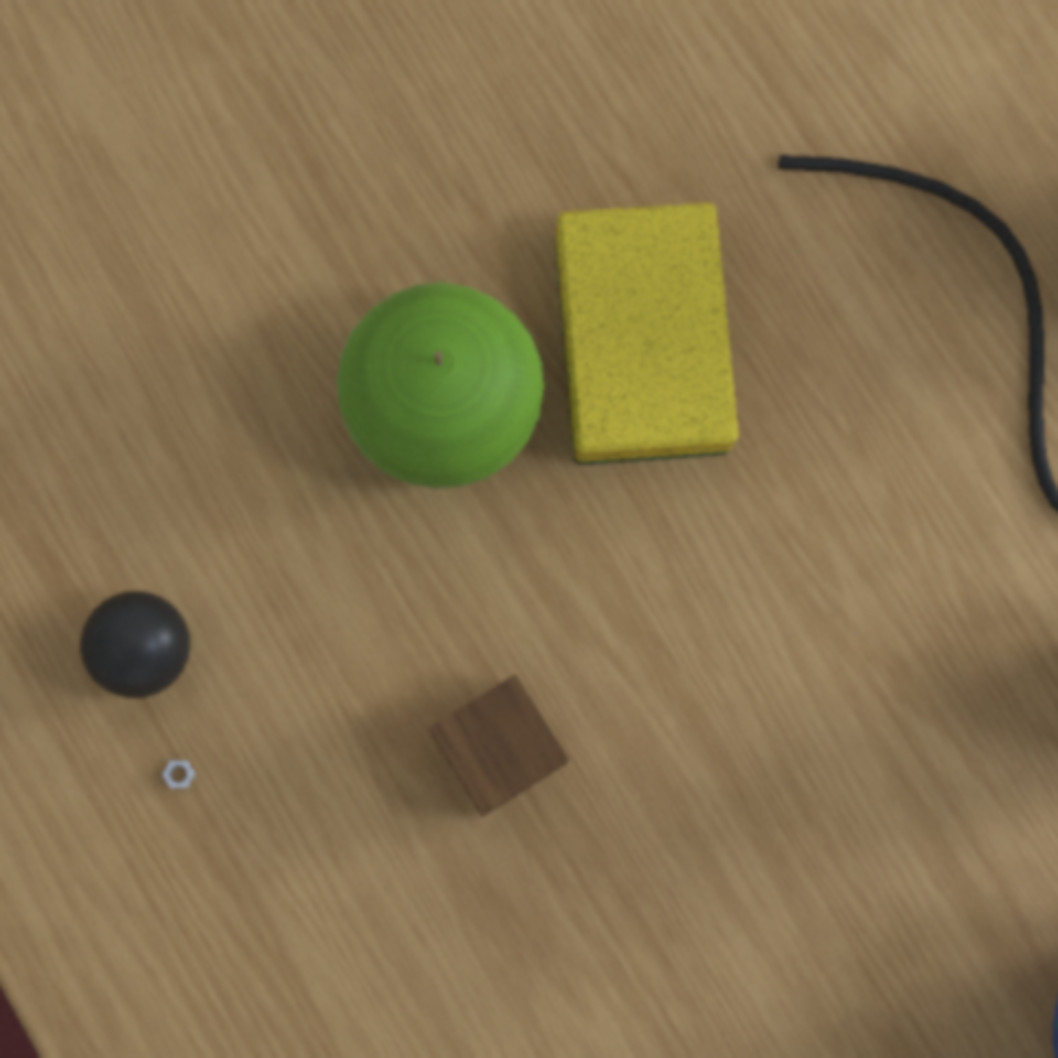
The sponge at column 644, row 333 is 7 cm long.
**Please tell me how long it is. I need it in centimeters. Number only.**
7

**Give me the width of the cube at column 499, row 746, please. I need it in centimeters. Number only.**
3

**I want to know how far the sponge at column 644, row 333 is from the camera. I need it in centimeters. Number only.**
54

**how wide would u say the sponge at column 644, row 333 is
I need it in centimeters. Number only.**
4

